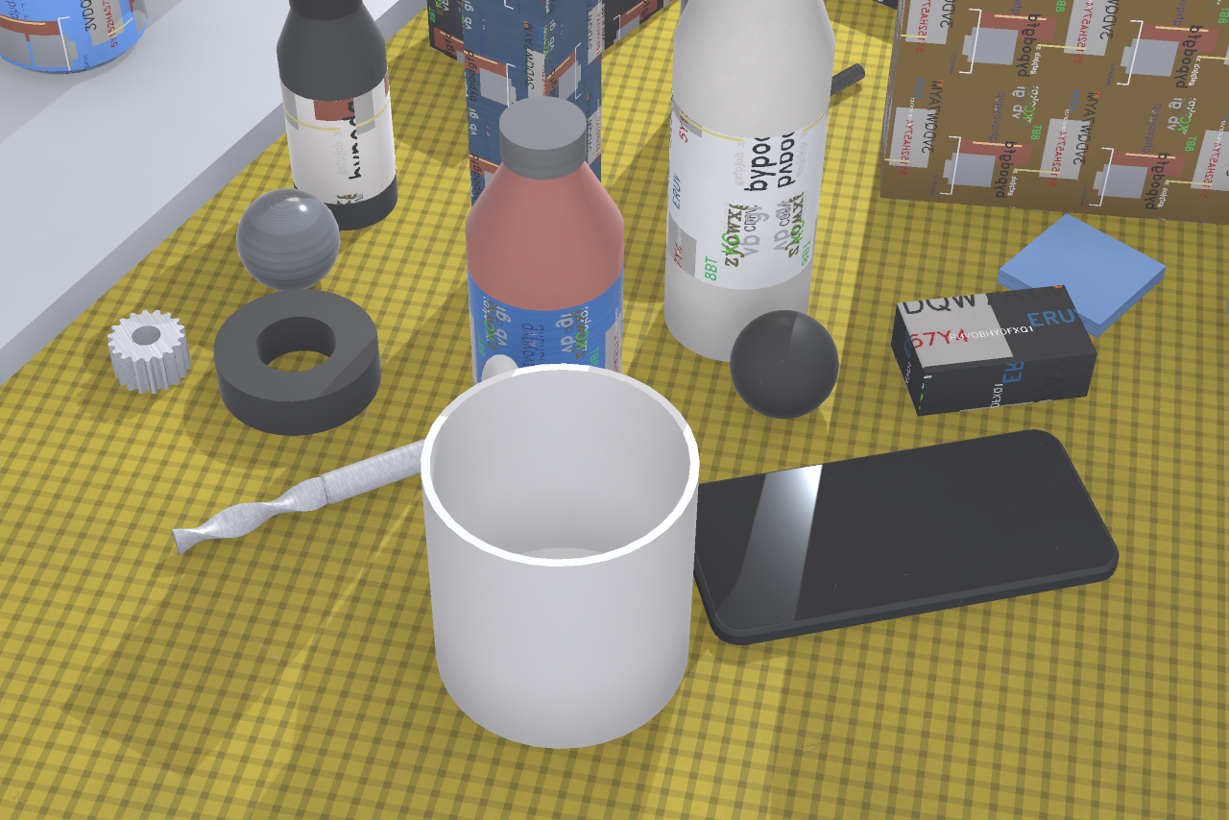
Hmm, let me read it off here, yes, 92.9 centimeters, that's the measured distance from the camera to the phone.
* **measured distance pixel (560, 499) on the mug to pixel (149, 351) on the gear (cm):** 22.8
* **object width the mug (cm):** 10.7
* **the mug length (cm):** 15.9
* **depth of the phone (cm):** 92.9
